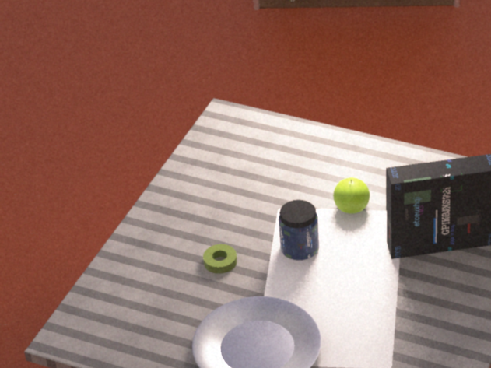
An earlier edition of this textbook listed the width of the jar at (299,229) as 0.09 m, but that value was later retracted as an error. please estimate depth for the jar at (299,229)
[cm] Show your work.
Actual size ≈ 8.1 cm
Edge pixels: (279, 231), (318, 229)
Size in the image = √((318 - 279)² + (231 - 229)²) = 39 px
Focal length ≈ 1530 px
Distance = focal length · actual size / size in the image = 1530 · 8.1 / 39 = 317.8 cm
